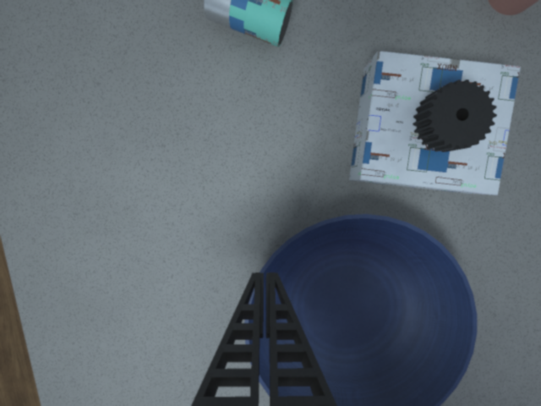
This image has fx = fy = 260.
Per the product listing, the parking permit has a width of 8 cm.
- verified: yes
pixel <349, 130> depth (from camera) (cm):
23
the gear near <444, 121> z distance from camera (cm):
18
